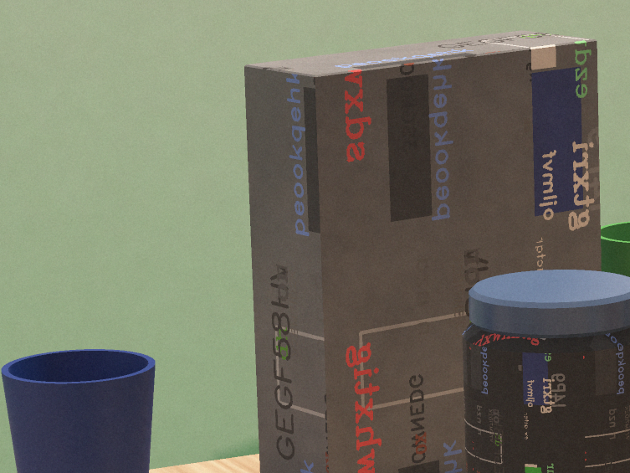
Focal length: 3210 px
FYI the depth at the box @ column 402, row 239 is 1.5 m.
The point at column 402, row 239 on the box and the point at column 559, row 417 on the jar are 0.21 m apart.
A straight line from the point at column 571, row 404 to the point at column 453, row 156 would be 0.23 m long.
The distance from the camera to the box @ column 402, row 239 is 1.5 m.
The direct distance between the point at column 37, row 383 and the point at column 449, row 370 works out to 0.26 m.
